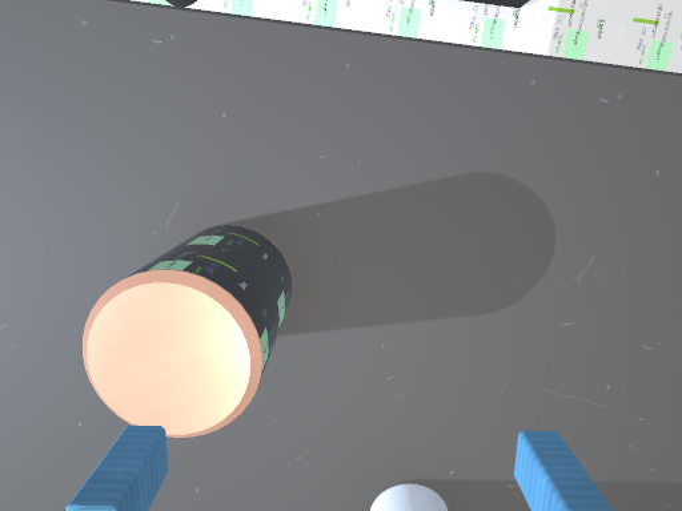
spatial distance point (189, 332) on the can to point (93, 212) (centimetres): 14.6
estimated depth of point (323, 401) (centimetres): 32.8
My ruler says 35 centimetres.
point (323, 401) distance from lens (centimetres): 35
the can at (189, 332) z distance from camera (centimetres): 21.4
